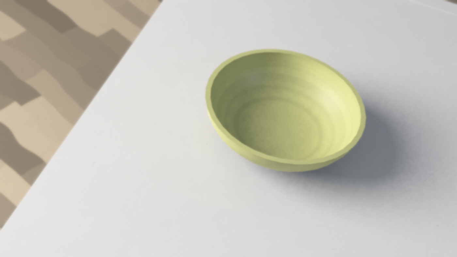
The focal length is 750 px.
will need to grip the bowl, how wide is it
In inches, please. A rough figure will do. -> 4 in
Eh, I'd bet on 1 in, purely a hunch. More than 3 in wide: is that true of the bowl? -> Yes
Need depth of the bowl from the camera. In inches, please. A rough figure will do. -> 18 in
